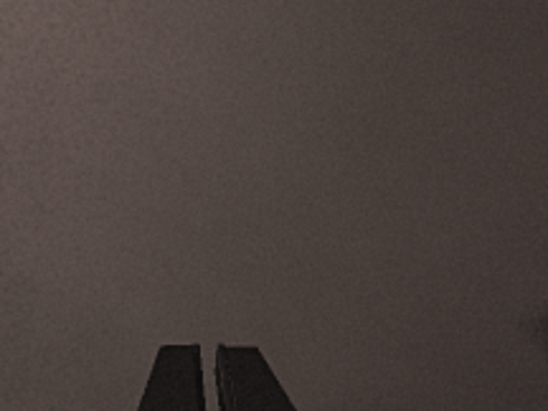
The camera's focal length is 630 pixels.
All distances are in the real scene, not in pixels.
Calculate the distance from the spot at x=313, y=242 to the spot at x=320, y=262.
Roughly 0.007 meters in a straight line.
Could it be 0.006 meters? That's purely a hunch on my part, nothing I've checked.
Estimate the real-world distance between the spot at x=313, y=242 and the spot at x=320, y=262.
0.007 meters or so.
